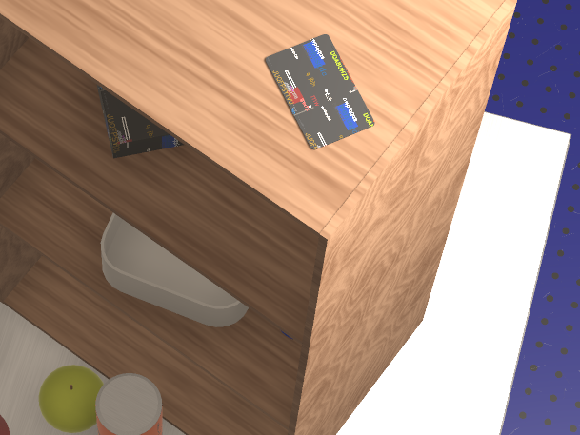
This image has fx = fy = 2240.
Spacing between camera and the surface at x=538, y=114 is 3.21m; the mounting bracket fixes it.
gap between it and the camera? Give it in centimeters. That's 321 centimetres.
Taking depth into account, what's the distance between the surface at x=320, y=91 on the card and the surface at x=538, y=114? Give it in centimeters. 159 centimetres
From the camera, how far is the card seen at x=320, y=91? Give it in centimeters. 166 centimetres.
